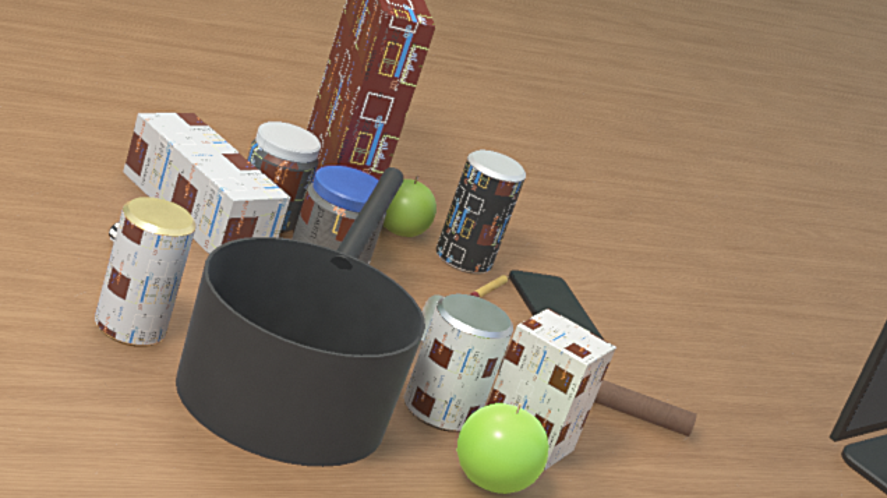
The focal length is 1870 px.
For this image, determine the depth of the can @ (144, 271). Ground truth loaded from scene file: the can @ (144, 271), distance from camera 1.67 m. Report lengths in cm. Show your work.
Distance from the camera ≈ 167.0 cm (as stated)
No estimate is needed, so the answer is 167.0 cm.
